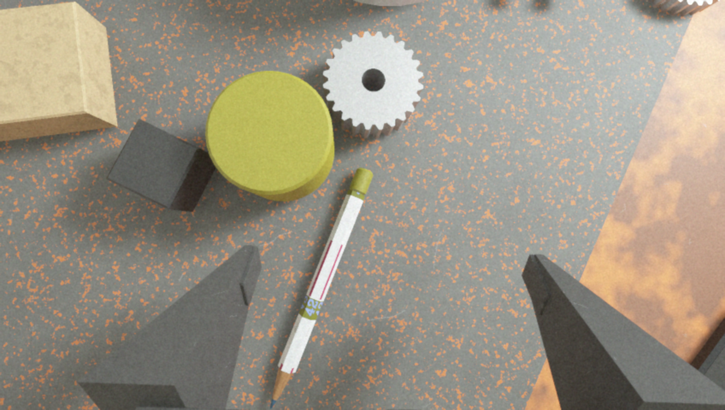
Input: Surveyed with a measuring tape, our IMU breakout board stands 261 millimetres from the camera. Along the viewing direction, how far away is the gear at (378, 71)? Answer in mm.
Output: 171
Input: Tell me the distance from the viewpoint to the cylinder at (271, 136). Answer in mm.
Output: 145
